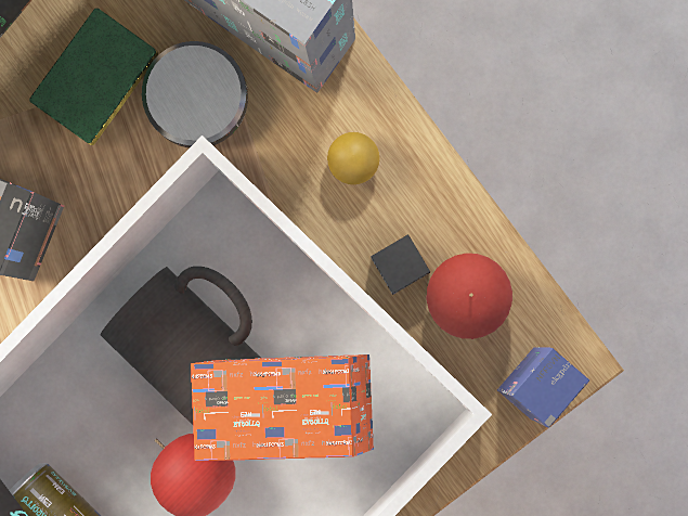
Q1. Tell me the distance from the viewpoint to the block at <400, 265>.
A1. It's roughly 1.79 m from the lens.

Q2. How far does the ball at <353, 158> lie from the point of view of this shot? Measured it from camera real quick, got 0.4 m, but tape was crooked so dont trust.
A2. I'd say 1.78 m.

